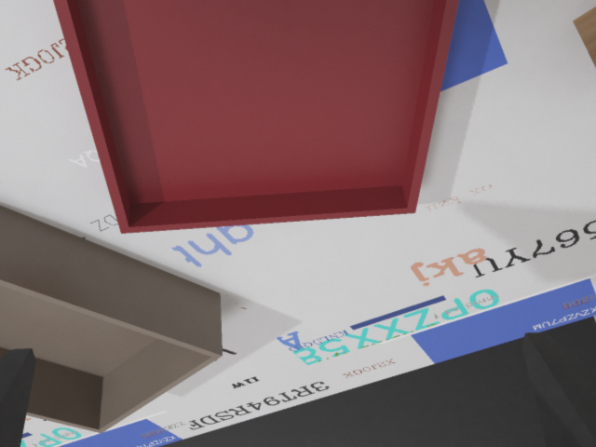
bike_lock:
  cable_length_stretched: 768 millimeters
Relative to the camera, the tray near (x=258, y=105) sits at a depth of 237 millimeters.
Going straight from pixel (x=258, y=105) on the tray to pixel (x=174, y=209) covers 53 millimeters.
